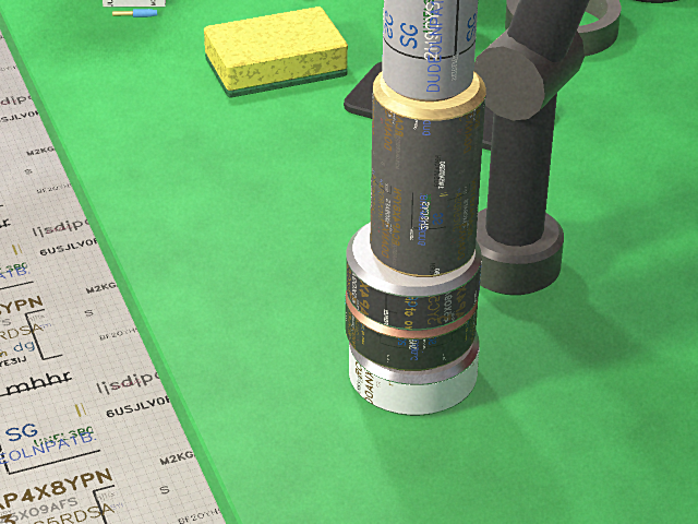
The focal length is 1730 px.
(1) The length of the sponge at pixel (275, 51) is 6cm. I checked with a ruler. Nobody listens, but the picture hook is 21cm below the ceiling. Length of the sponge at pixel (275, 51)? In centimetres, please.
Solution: The answer is 6cm.
